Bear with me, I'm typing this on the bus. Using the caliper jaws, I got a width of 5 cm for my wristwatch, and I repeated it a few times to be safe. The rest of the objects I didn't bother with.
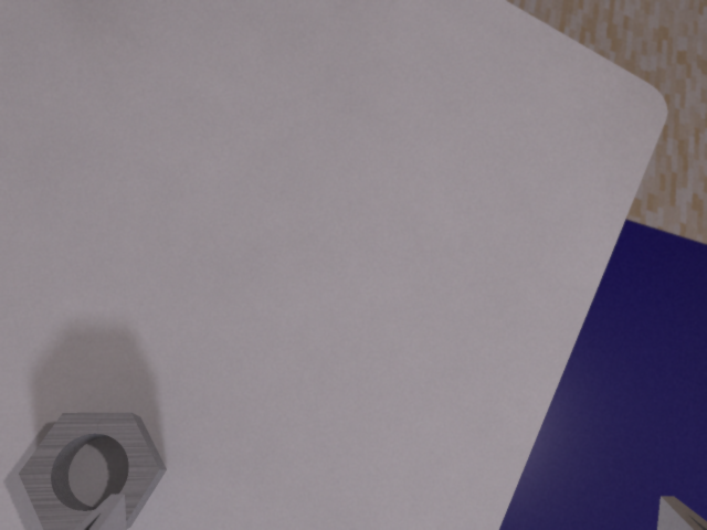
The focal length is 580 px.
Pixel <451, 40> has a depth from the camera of 31 cm.
